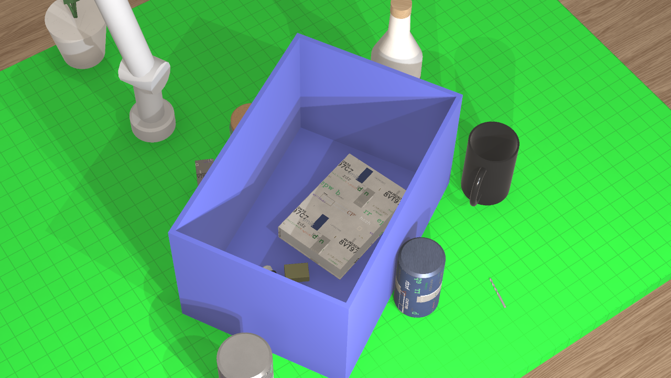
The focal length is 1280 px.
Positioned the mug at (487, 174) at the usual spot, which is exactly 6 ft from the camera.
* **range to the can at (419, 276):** 6 ft.
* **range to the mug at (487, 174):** 6 ft.
